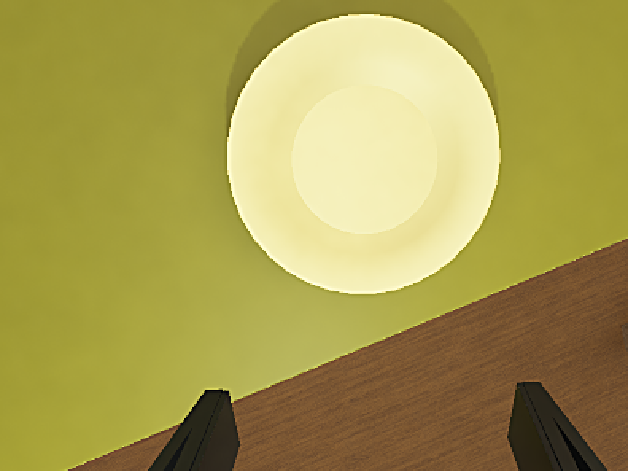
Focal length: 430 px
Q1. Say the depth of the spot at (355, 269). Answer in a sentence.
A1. I'd say 333 mm.

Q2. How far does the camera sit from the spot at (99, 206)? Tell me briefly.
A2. Somewhere near 331 mm.

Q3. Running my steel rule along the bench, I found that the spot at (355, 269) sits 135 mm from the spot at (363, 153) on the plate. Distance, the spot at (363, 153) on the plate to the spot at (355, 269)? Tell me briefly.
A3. From what you told me, 135 mm.

